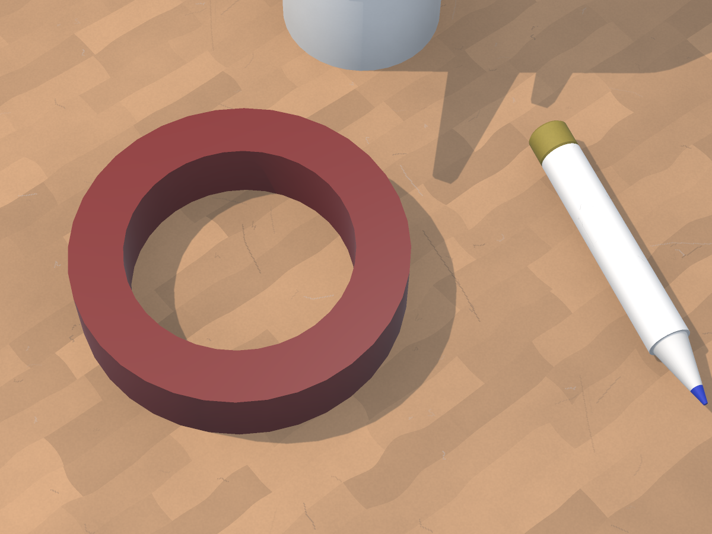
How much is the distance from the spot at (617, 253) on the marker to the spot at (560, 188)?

About 3.3 centimeters.

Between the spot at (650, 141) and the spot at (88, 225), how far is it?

About 20.3 centimeters.

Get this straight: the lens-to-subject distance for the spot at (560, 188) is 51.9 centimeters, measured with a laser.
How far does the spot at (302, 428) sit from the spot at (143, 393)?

About 5.2 centimeters.

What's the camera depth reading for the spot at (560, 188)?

51.9 centimeters.

